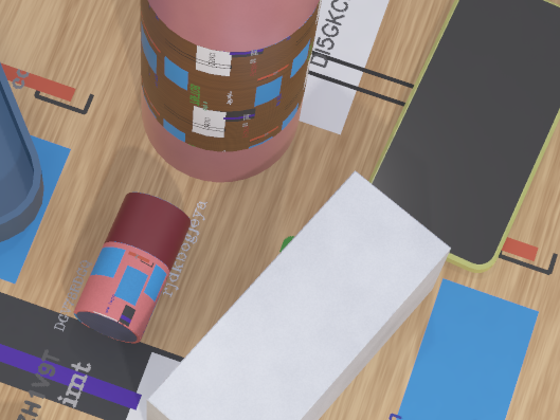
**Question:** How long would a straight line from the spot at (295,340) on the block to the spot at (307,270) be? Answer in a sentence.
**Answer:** The segment joining the spot at (295,340) on the block and the spot at (307,270) has a length of 32 mm.

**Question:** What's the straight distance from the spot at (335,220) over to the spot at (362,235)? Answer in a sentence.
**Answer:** The vector from the spot at (335,220) to the spot at (362,235) has a length of 14 mm.

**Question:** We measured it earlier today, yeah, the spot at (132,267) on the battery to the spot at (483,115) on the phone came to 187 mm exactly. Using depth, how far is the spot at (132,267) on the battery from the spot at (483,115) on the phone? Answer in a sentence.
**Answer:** The vector from the spot at (132,267) on the battery to the spot at (483,115) on the phone has a length of 187 mm.

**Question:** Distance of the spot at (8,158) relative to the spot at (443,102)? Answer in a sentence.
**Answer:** The spot at (443,102) and the spot at (8,158) are 207 mm apart.

